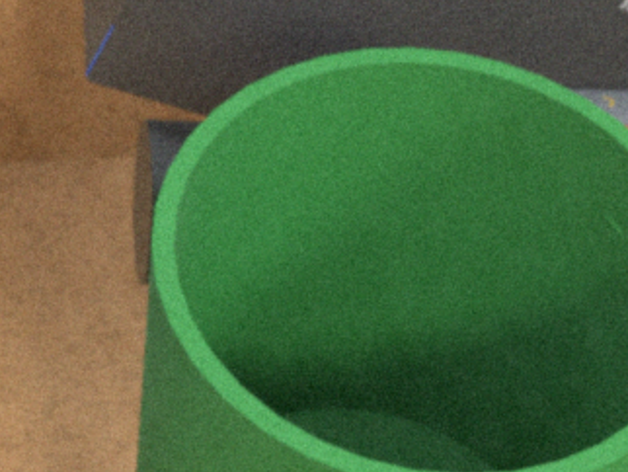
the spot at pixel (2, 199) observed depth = 0.52 m.
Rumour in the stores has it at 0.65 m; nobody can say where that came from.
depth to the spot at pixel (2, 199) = 0.52 m.
